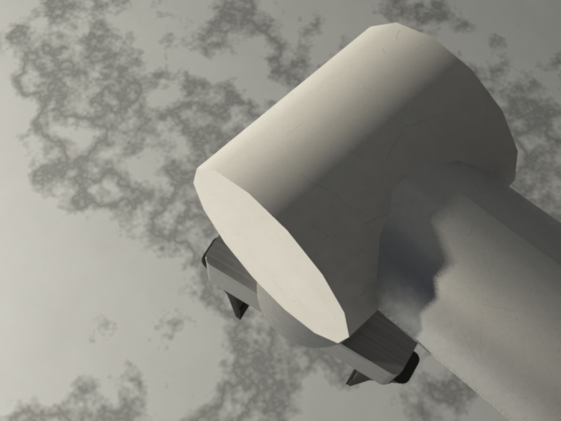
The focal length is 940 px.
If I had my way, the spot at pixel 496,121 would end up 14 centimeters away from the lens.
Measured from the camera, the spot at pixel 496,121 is 23.5 centimeters away.
